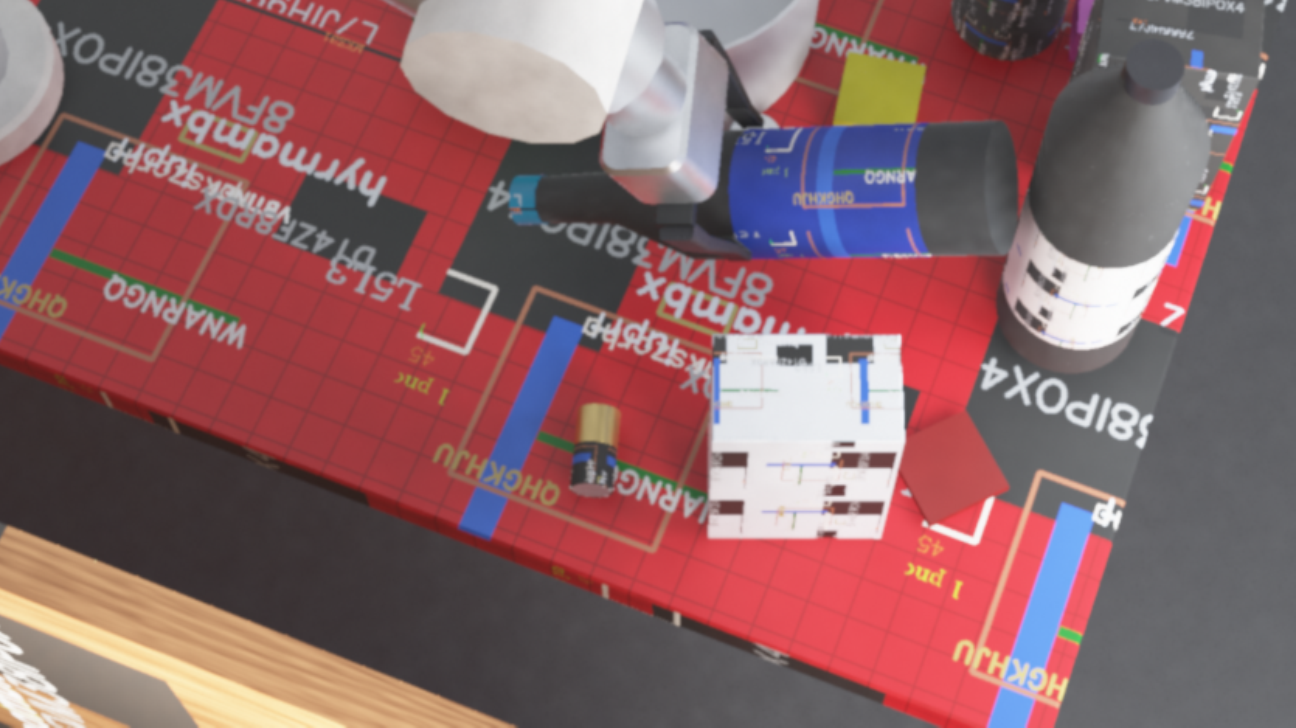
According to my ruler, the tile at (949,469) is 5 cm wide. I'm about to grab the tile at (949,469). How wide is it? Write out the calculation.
Physical size = 5.0 cm (your figure)
Answer: 5.0 cm
